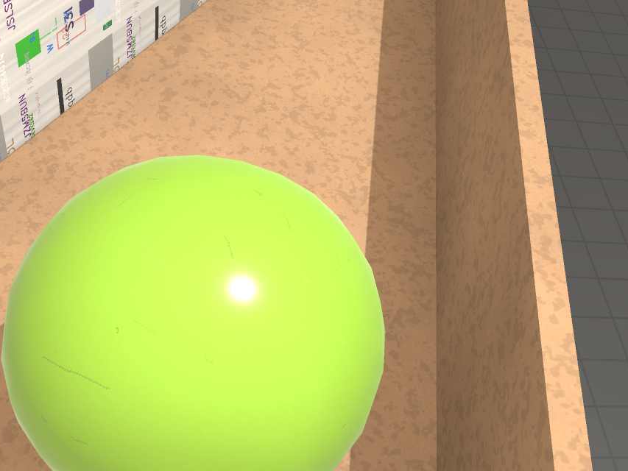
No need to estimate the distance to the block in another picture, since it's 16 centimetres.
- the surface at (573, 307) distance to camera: 25 centimetres
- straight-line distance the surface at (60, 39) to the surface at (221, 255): 14 centimetres
